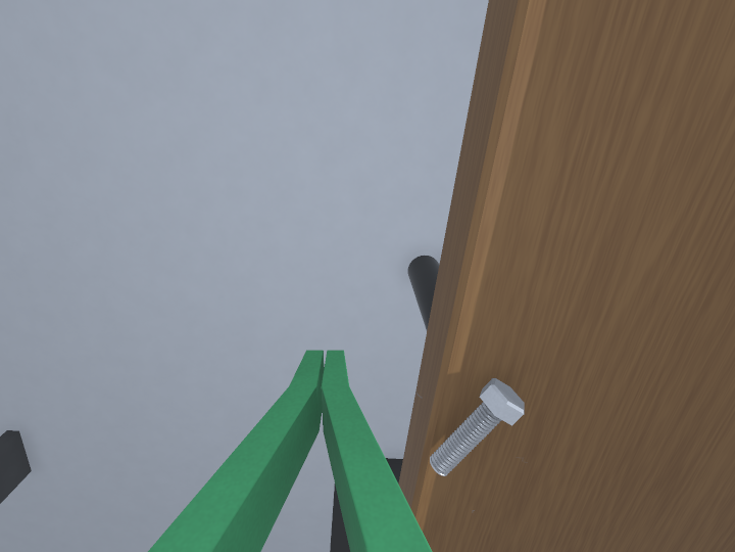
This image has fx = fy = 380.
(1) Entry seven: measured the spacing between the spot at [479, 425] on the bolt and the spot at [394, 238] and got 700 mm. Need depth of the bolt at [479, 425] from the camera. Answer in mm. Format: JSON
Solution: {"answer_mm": 93}
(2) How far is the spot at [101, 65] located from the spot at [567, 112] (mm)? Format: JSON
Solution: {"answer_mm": 839}
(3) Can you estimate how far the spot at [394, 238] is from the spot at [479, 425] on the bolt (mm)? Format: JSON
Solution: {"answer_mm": 700}
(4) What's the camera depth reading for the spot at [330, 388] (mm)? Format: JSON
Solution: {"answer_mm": 69}
